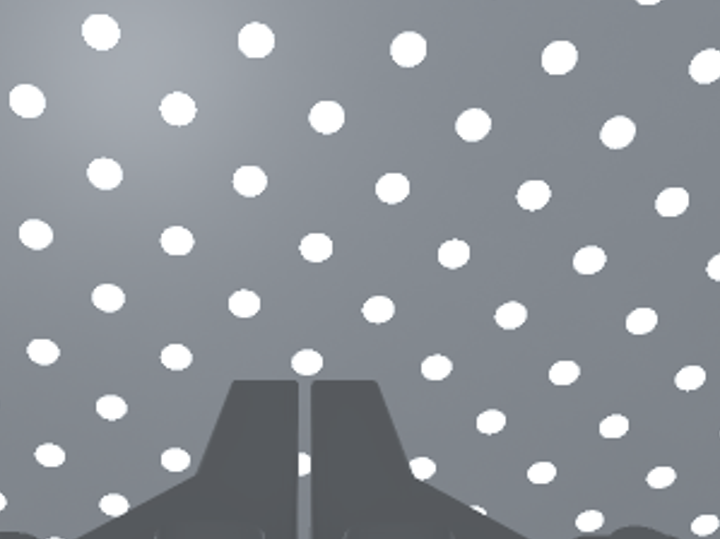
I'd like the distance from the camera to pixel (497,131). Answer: The range from the camera to pixel (497,131) is 20.8 centimetres.
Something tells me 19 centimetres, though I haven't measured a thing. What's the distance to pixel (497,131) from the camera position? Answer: Pixel (497,131) sits 20.8 centimetres from the camera.
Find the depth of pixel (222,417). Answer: The distance between the lens and pixel (222,417) is 8.1 centimetres.
